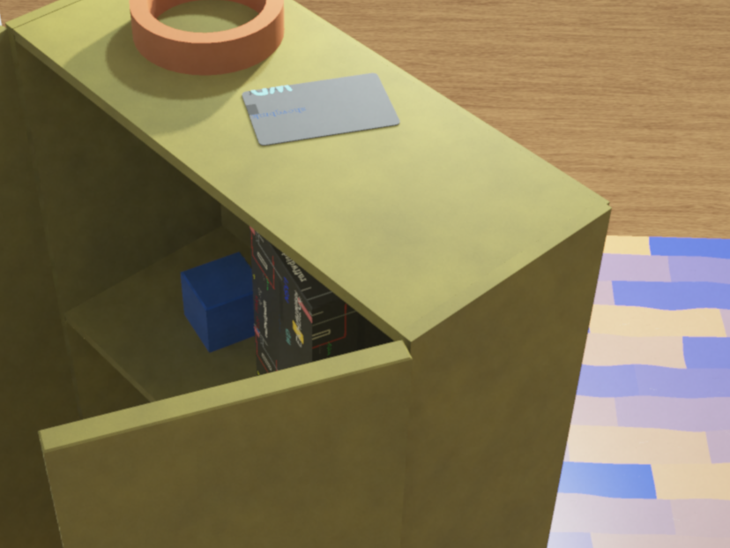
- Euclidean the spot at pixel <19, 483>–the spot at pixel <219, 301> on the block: 10.1 inches.
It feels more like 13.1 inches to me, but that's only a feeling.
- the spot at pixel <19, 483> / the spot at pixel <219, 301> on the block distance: 10.1 inches.
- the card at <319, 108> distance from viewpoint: 32.5 inches.
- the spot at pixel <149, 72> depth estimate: 33.5 inches.
